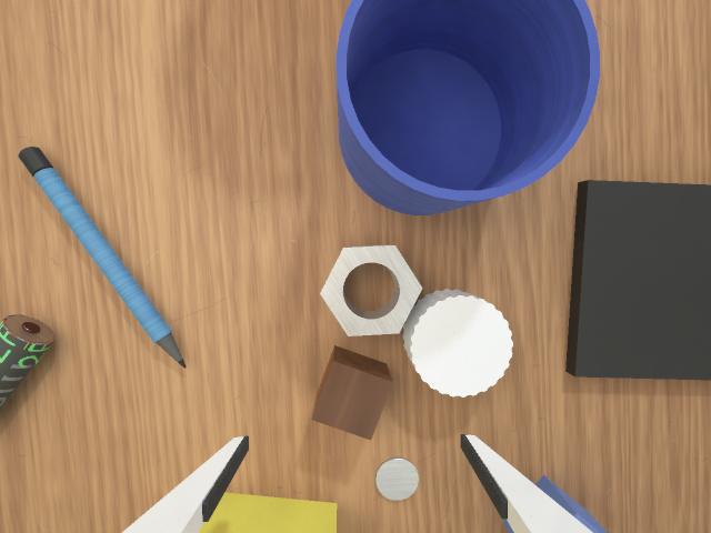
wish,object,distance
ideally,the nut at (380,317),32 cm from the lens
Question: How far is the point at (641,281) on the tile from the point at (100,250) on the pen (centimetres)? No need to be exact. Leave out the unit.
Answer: 25

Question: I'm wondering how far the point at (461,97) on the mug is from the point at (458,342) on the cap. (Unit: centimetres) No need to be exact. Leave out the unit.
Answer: 11

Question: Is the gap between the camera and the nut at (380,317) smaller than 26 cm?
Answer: Yes.

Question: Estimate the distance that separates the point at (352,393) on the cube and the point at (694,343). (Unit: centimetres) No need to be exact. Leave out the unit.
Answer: 16

